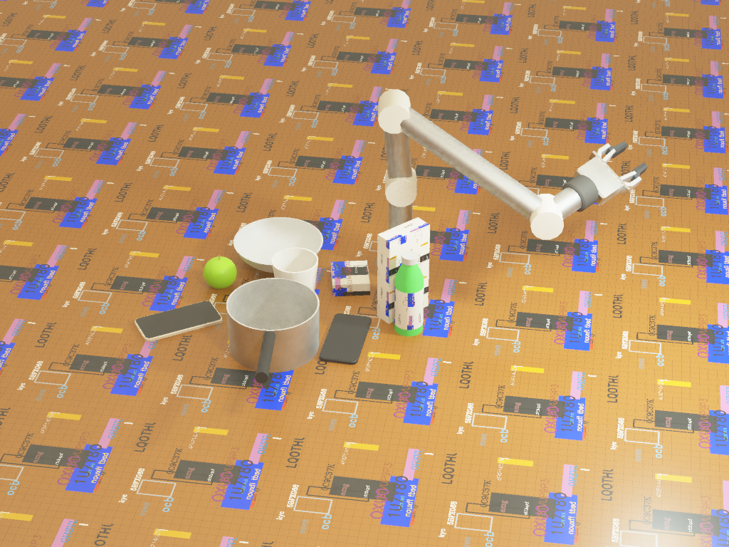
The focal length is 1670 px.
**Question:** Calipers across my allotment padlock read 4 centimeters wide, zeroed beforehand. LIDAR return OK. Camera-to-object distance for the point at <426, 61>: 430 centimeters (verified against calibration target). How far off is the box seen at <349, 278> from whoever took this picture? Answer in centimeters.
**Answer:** Approx. 341 centimeters

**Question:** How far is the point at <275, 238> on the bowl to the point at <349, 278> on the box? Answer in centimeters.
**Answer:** Approx. 24 centimeters

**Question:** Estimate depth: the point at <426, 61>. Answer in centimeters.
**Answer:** 430 centimeters

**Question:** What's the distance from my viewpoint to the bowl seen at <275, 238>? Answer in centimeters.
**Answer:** Approx. 356 centimeters

